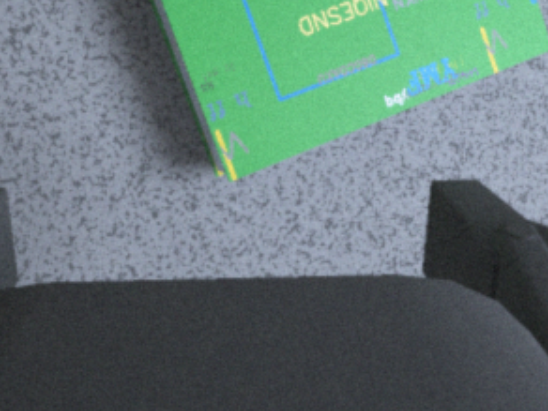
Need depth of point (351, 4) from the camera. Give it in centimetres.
21.8 centimetres
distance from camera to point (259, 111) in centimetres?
21.2 centimetres
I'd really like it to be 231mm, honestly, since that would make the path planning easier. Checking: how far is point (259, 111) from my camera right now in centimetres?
21.2 centimetres
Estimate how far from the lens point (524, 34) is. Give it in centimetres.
23.9 centimetres
